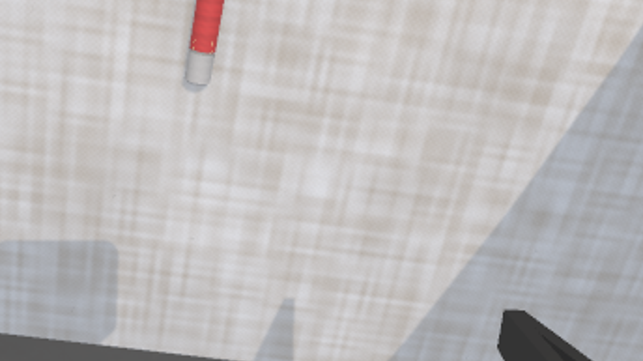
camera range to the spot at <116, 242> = 22.1 cm.
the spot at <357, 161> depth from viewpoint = 22.1 cm.
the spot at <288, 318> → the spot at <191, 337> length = 3.8 cm.
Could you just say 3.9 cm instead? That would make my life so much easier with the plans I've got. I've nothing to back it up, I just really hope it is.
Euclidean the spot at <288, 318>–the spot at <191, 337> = 3.8 cm.
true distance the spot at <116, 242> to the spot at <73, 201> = 2.1 cm.
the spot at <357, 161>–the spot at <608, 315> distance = 11.6 cm.
